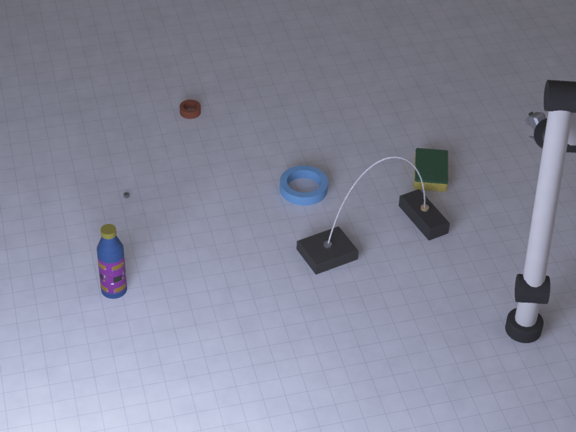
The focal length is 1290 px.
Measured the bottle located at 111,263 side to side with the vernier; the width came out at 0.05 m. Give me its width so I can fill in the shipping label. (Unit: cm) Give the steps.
True size ≈ 5.0 cm (given)
There's nothing to calculate: the width is 5.0 cm.
